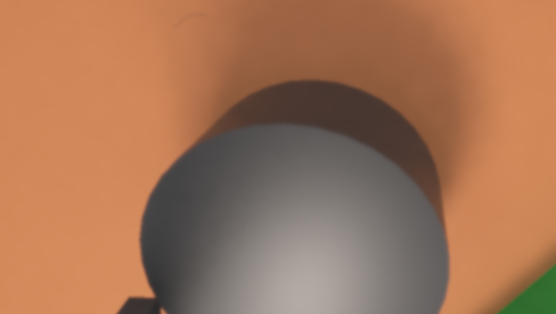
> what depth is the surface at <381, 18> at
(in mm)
Roughly 95 mm.
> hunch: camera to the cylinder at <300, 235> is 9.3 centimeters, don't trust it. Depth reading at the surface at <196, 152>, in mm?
About 86 mm.
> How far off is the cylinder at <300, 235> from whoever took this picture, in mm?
Roughly 88 mm from the viewpoint.
